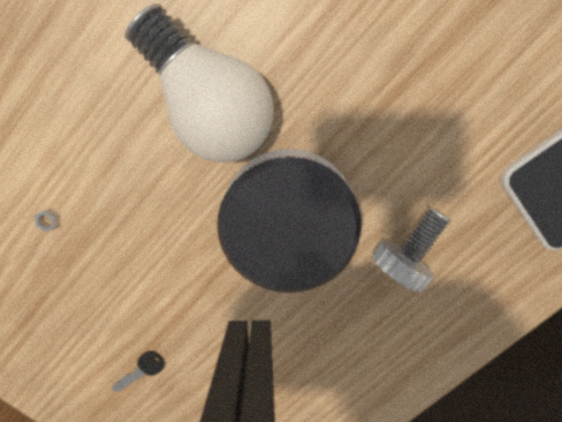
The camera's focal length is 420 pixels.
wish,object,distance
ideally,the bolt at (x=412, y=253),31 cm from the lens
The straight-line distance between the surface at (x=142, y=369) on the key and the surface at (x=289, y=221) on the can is 17 cm.
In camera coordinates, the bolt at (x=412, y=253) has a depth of 25 cm.
